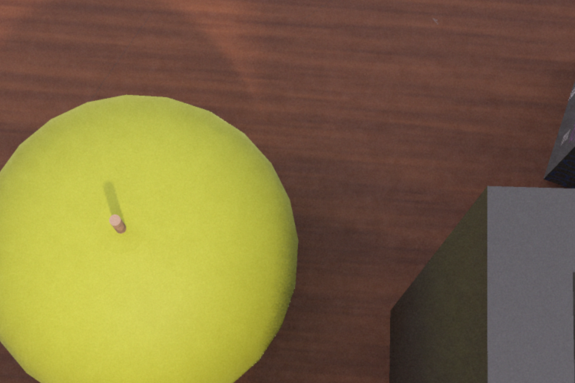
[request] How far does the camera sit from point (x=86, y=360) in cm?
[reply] 28.4 cm
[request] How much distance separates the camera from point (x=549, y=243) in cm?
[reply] 18.3 cm
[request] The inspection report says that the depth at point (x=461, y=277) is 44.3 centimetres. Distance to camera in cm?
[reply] 44.3 cm
